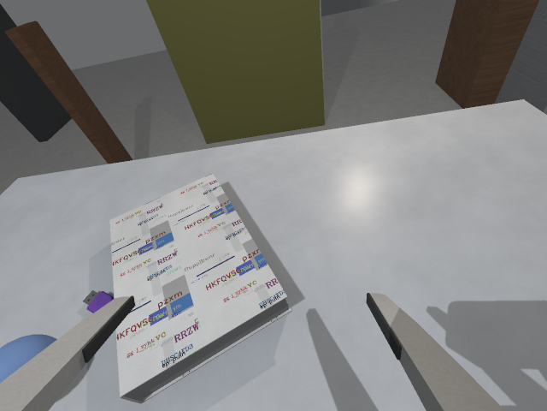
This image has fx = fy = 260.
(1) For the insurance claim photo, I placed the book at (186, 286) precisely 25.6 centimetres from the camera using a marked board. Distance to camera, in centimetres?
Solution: 25.6cm
